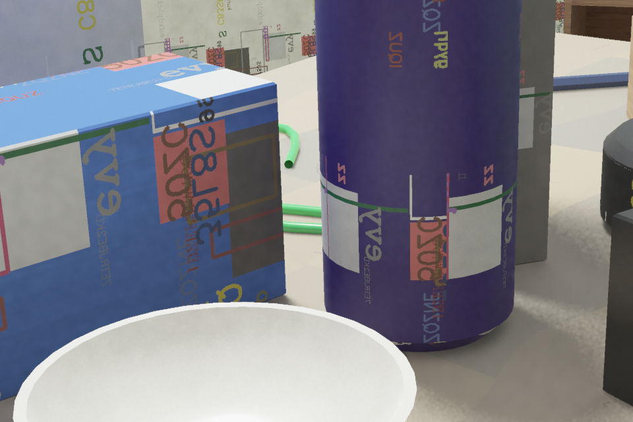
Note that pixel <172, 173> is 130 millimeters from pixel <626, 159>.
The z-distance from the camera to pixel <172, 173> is 291 millimeters.
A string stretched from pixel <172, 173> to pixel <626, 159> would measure 130 millimeters.
